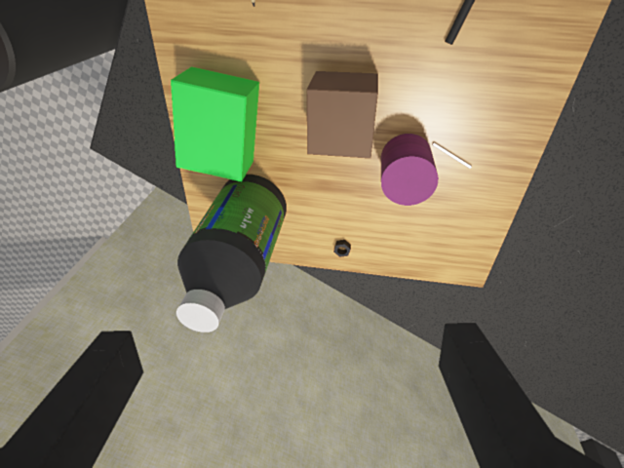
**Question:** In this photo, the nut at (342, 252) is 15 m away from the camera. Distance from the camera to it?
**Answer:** I think there's been a mix-up: it looks like 15.2 inches, not 15 m.

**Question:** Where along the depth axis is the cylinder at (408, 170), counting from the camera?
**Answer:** 10.9 inches.

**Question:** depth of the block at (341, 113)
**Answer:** 10 inches.

